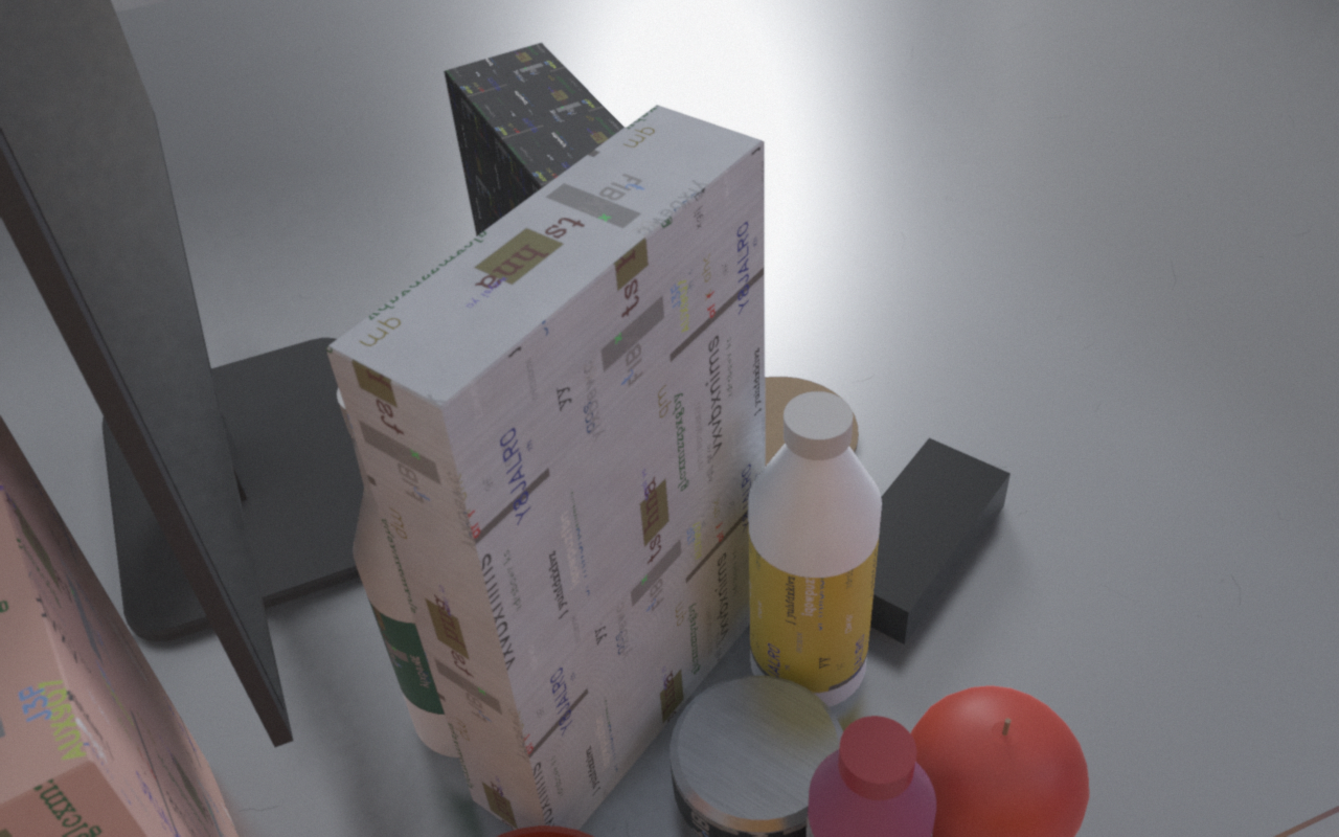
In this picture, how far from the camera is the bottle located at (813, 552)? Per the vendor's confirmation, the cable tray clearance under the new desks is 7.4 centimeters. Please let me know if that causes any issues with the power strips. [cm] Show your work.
Real size ≈ 5.8 cm
Opposite edges: (749, 542), (875, 553)
Apparent size = sqrt((875 - 749)^2 + (553 - 542)^2) = 126 px
Focal length ≈ 1240 px
Depth = focal length * real size / apparent size = 1240 * 5.8 / 126 = 57.1 cm
